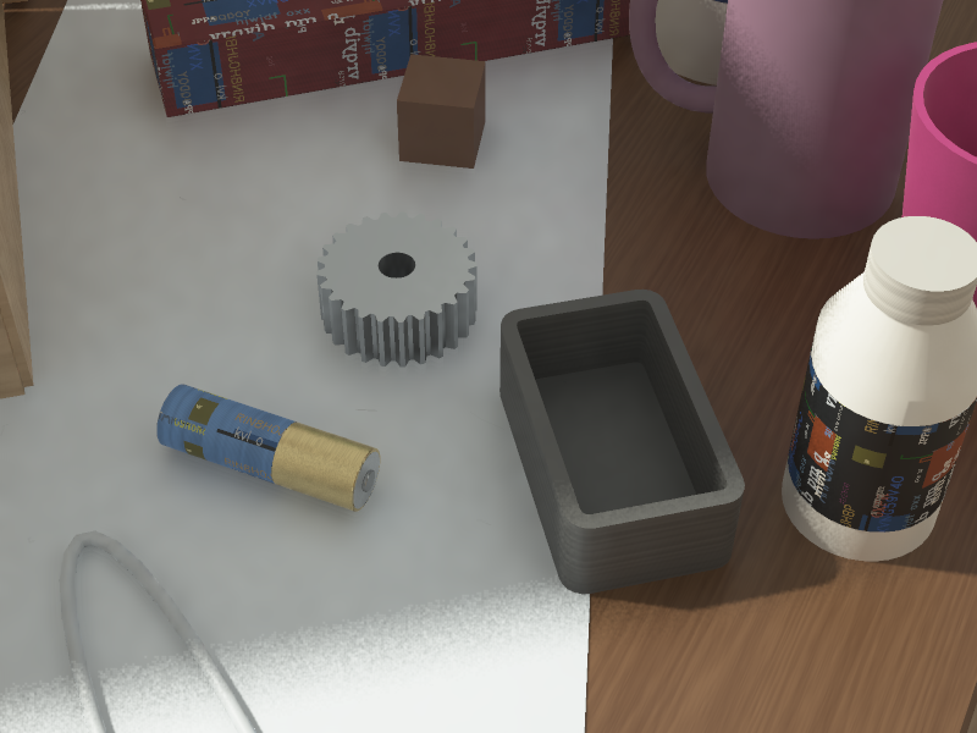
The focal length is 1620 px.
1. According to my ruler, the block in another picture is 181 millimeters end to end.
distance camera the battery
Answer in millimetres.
509
